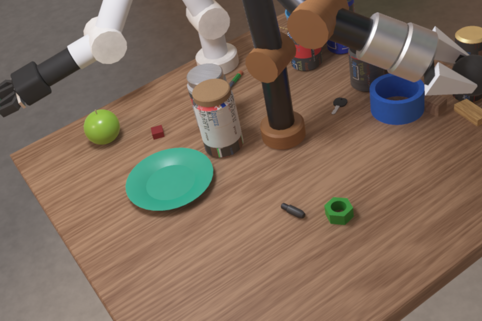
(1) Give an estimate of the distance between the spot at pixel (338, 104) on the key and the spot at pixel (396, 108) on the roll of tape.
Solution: 5 in
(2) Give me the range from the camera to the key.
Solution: 46.7 in
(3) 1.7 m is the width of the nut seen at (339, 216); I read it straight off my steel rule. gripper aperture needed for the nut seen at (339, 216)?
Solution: Roughly 1.7 in. The 1.7 m figure must have the wrong number or unit.
